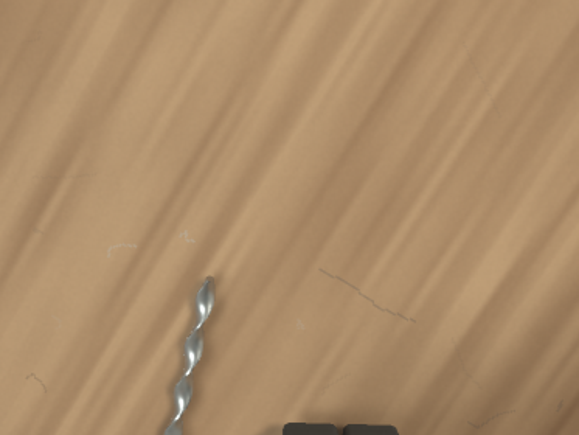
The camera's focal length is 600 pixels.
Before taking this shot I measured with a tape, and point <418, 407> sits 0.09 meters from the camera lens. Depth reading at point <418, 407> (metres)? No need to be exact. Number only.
0.09
